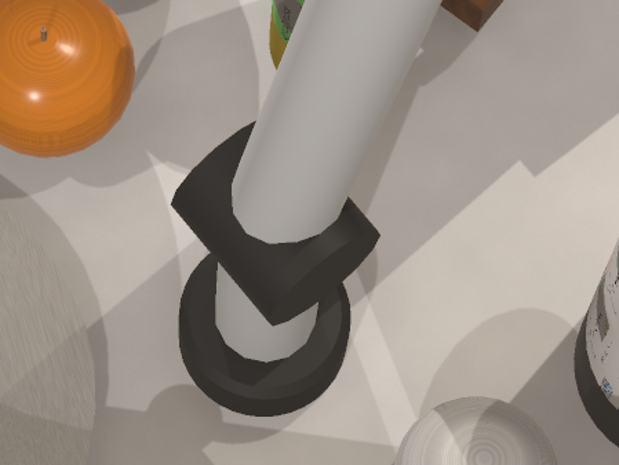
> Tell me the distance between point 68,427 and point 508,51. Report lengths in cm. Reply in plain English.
approx 25.3 cm
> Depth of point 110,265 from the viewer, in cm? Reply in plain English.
Roughly 132.9 cm.
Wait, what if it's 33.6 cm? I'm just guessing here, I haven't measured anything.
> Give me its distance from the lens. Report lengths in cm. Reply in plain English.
Roughly 132.9 cm from the viewpoint.
